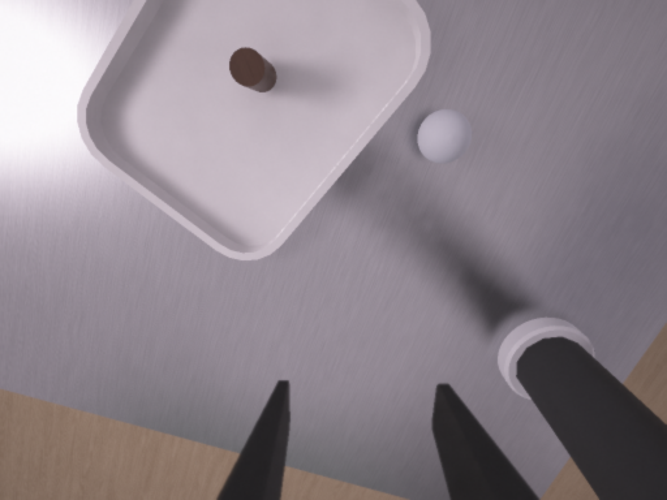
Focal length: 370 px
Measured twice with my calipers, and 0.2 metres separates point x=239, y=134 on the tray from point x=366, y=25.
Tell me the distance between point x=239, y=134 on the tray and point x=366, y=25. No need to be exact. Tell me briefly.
I get 0.2 metres.
